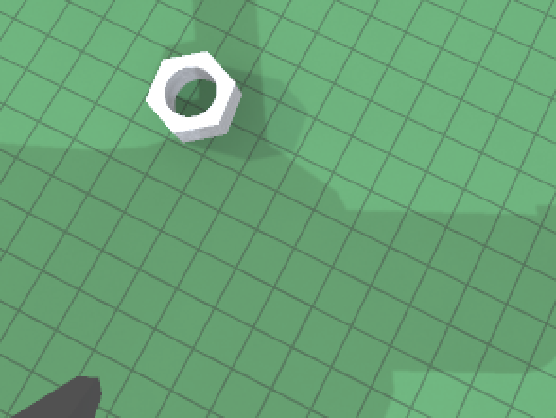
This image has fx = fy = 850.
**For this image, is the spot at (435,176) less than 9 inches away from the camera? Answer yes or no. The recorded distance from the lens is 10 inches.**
No.

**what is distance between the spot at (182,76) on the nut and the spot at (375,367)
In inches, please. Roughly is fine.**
~4 inches.

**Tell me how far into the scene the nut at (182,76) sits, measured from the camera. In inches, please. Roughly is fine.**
~10 inches.

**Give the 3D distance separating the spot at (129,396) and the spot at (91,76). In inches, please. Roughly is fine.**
~4 inches.

